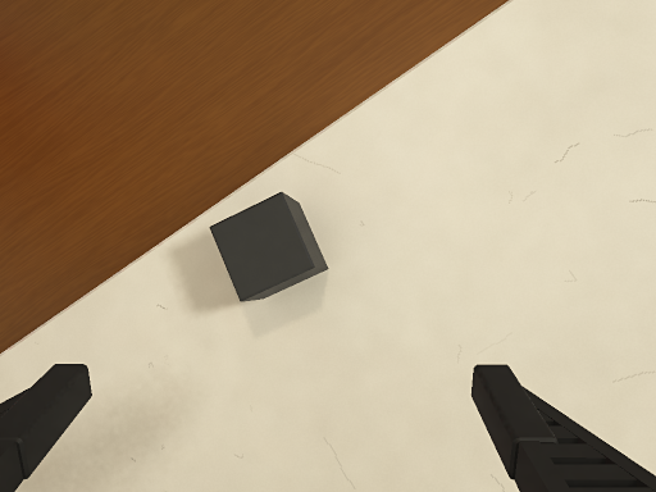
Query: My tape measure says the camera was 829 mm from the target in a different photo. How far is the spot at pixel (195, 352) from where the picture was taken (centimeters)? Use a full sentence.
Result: The z-distance from the camera to the spot at pixel (195, 352) is 26.3 centimetres.
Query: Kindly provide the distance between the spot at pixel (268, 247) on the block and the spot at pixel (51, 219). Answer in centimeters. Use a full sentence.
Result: Measured point to point, the spot at pixel (268, 247) on the block and the spot at pixel (51, 219) are 94.5 centimetres apart.
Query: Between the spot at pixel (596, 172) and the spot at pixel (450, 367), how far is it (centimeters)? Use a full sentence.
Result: A string stretched from the spot at pixel (450, 367) to the spot at pixel (596, 172) would measure 11.1 centimetres.
